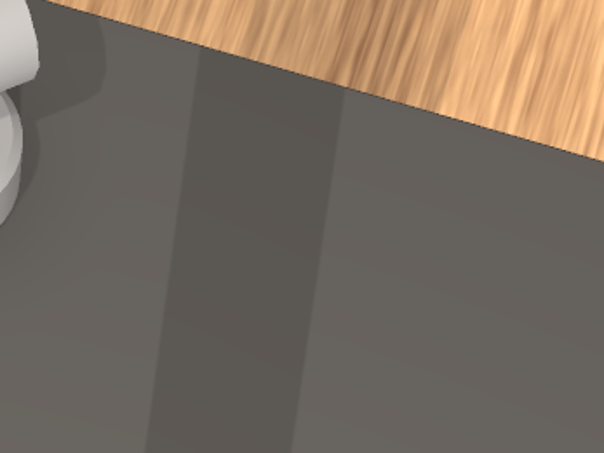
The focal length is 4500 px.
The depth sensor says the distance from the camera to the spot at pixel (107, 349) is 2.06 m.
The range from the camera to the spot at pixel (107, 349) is 2.06 m.
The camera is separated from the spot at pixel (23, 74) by 1.99 m.
